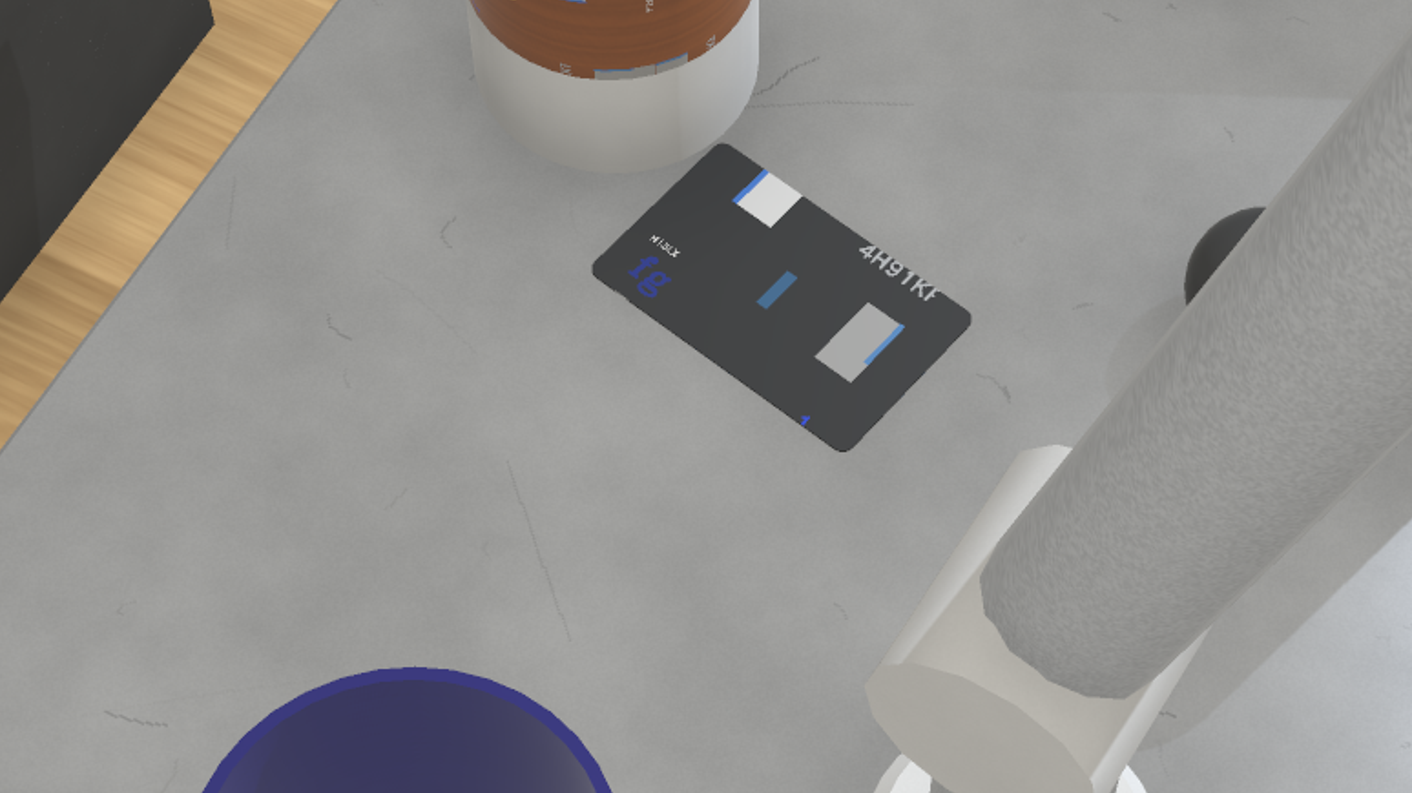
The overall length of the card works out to 0.085 m.
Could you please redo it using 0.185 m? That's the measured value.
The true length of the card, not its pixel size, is 0.185 m.
